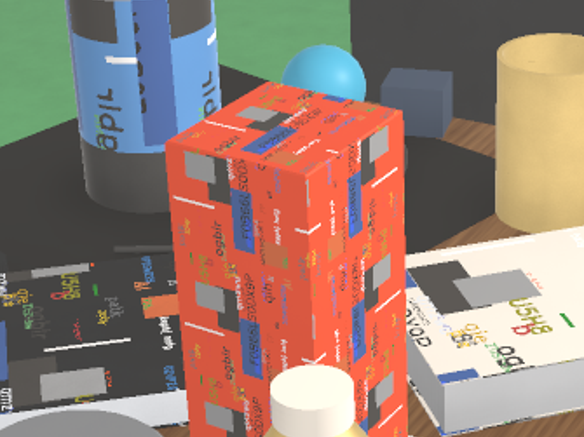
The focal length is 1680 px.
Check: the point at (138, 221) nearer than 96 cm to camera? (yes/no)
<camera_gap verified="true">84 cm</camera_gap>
Yes
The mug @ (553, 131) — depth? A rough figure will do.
78 cm
